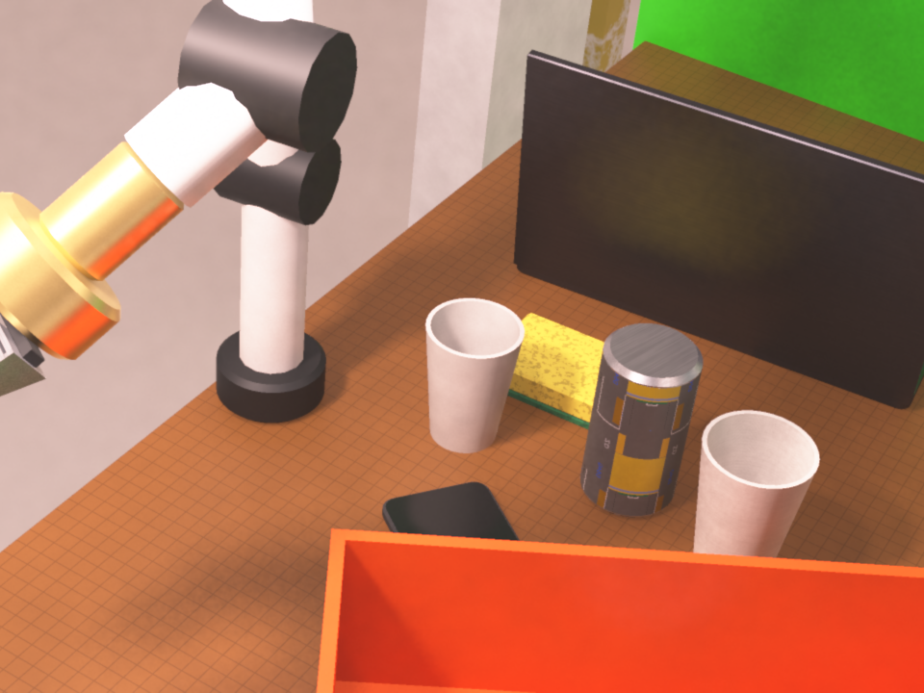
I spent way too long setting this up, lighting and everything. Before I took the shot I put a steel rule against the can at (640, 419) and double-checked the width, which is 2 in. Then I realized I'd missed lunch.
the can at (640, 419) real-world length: 4.2 in
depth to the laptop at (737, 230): 39.6 in
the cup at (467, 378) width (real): 1.8 in
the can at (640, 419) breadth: 2 in
